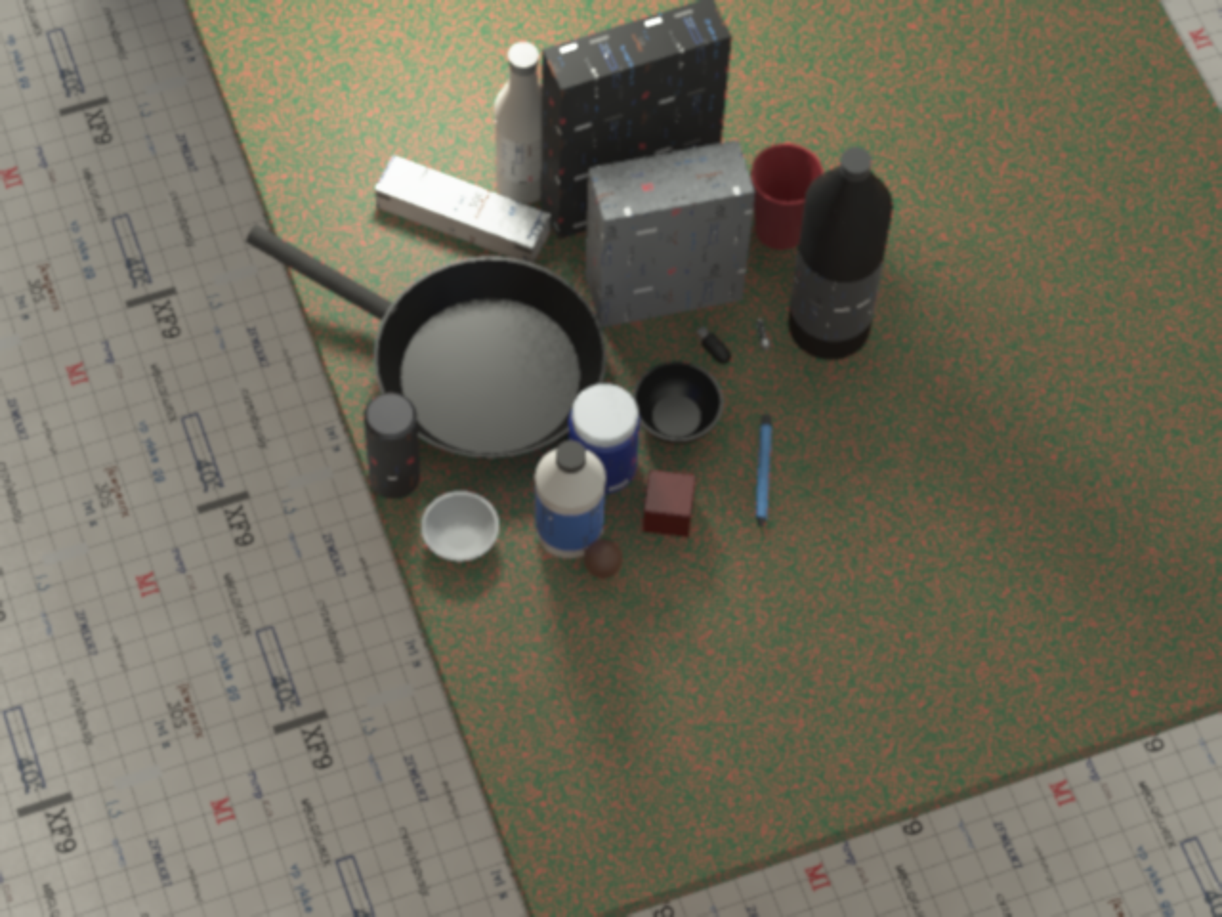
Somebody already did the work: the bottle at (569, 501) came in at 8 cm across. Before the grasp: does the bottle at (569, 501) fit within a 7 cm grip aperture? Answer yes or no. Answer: No.
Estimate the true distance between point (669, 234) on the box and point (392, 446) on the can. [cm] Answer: Straight line: 43 cm.
